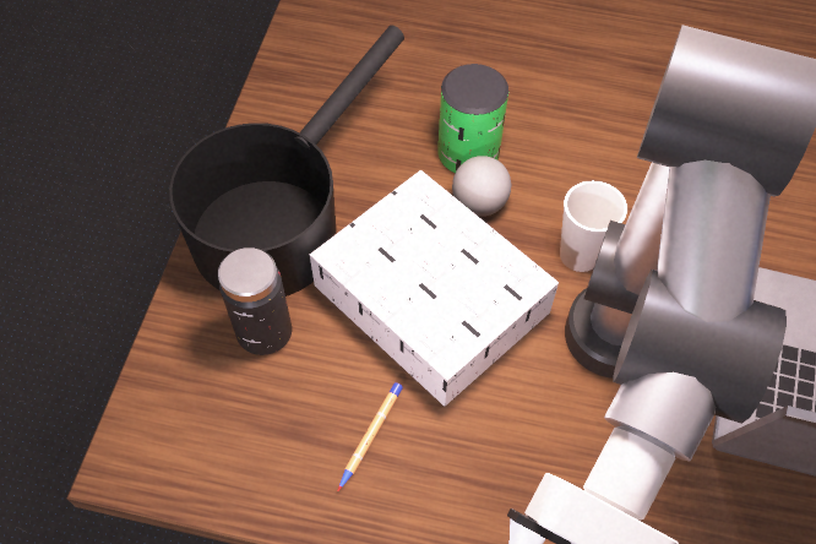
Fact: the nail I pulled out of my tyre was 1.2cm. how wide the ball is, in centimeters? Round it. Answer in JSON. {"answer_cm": 6}
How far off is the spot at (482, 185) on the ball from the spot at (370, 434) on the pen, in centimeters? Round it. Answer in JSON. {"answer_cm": 30}
